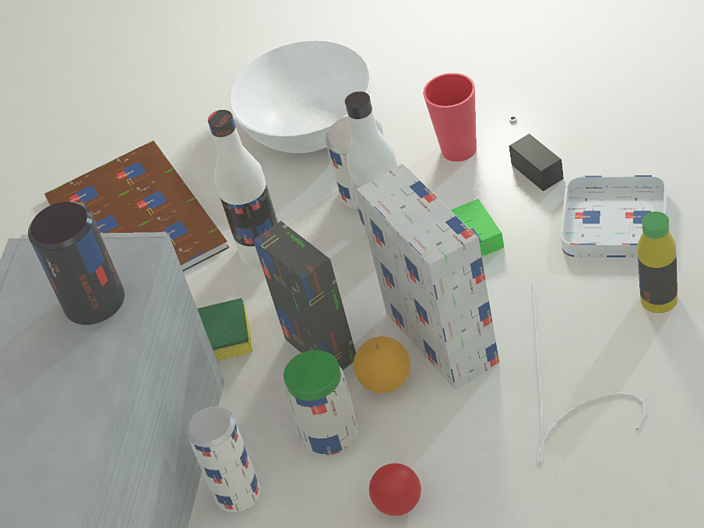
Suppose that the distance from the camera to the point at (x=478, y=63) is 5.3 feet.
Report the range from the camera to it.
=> 5.3 feet.
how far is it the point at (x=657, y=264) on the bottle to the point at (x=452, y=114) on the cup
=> ~0.9 feet.
